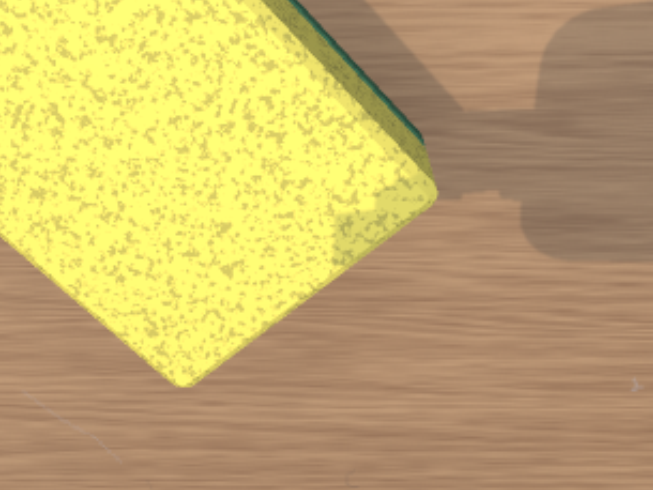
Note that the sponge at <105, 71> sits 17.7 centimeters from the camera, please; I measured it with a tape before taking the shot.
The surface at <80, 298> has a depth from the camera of 20 centimeters.
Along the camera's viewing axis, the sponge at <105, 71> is 17.7 centimeters out.
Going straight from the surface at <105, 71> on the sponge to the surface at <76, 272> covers 4.2 centimeters.
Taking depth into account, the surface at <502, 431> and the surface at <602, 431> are 2.4 centimeters apart.
